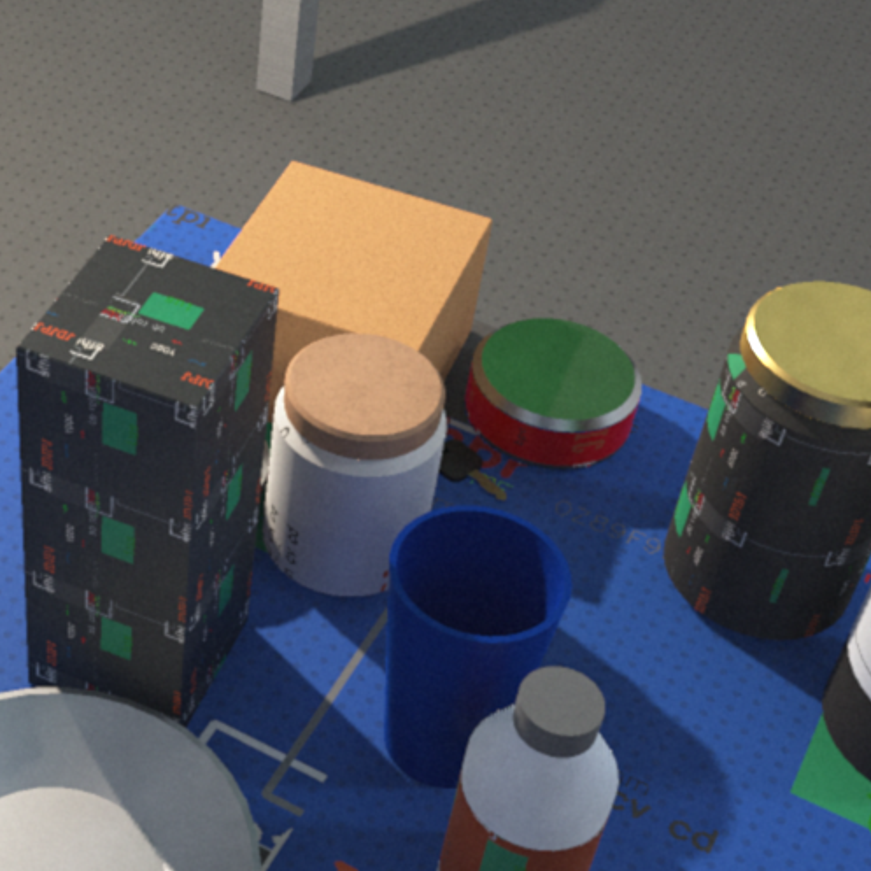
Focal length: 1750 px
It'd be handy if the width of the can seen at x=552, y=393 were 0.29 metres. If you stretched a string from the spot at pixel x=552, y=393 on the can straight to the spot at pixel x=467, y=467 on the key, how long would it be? Going straight from the spot at pixel x=552, y=393 on the can to the spot at pixel x=467, y=467 on the key covers 0.06 metres.
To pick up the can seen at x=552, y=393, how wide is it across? The can seen at x=552, y=393 measures 0.08 metres across.
